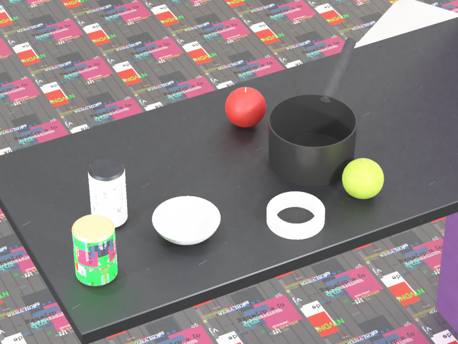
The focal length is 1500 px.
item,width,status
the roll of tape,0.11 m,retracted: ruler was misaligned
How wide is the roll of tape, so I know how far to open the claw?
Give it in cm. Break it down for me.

Distance ≈ 275.2 cm
Endpoints: (266, 215), (324, 215)
Apparent size = 324 − 266 = 58 px
True size = distance × apparent size / focal length = 275.2 × 58 / 1500 = 10.6 cm
